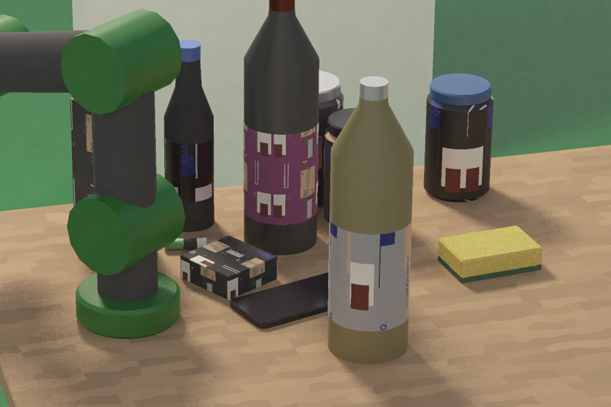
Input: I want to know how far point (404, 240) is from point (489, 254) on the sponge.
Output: About 0.8 ft.
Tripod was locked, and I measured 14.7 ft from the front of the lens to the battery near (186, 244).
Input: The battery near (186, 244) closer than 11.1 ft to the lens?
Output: Nope.
